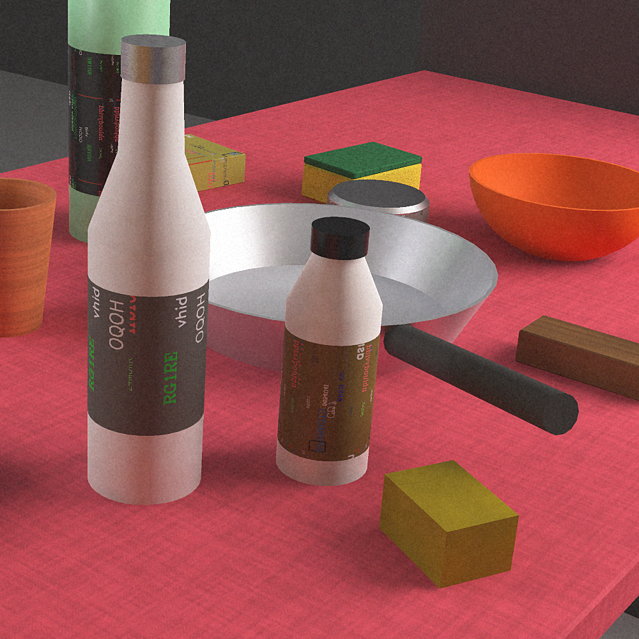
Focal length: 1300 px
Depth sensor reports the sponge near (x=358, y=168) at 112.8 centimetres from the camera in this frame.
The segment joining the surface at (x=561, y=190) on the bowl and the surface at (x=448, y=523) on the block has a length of 58.8 centimetres.
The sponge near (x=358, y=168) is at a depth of 112.8 centimetres.
